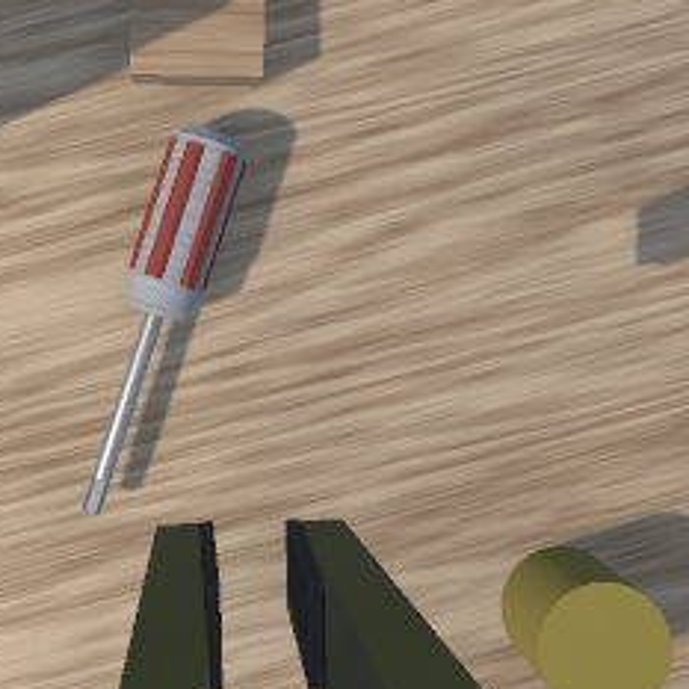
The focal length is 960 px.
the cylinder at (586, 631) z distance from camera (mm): 277
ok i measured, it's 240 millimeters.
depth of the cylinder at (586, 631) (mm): 240
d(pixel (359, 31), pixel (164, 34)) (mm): 53
